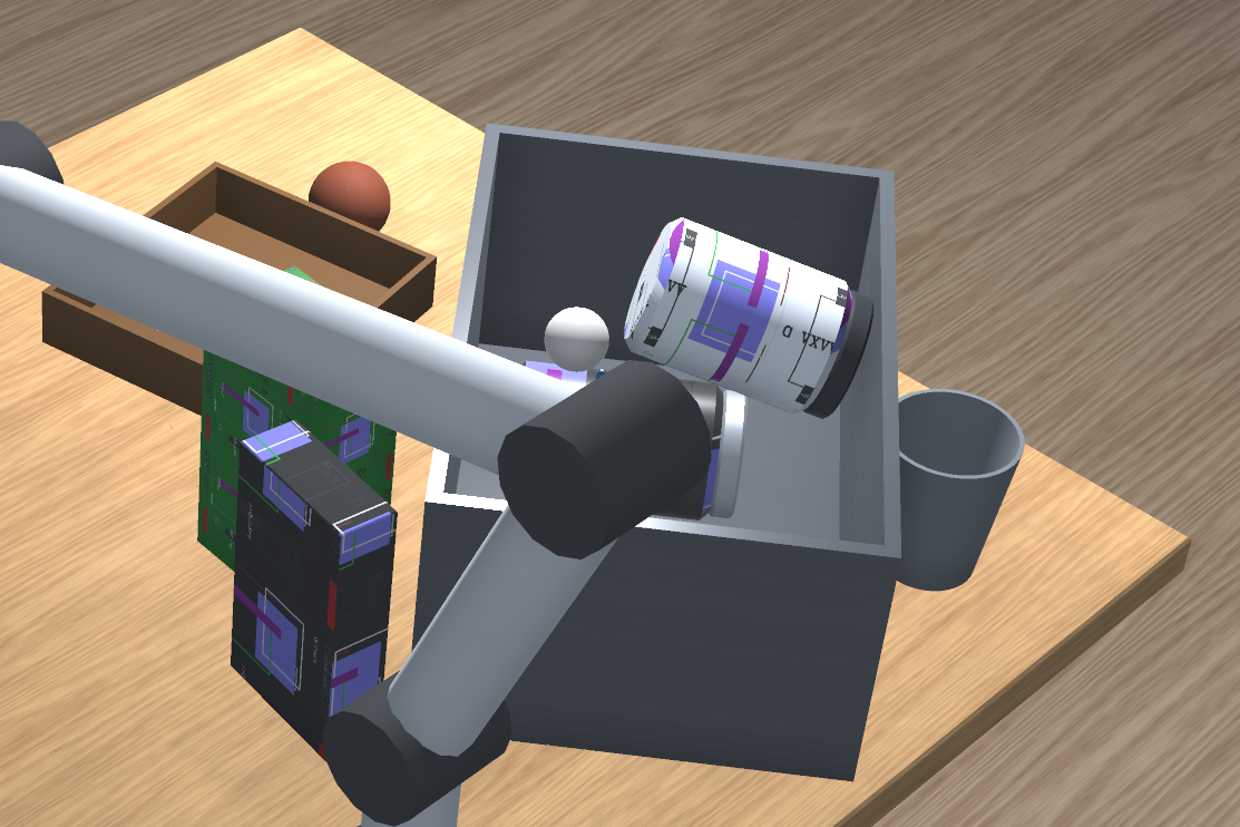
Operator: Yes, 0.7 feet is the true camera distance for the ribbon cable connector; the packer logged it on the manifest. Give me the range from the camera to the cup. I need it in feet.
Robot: 6.3
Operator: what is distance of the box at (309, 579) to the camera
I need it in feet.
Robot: 5.8
